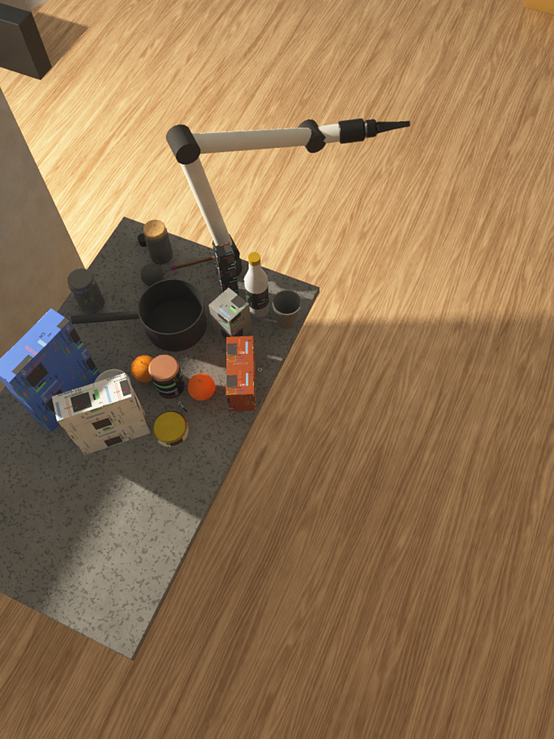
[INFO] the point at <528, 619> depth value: 2.26 m
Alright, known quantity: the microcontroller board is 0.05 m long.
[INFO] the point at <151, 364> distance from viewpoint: 1.63 m
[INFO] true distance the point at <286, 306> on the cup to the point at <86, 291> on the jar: 0.53 m
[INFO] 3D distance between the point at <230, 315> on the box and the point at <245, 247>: 1.4 m
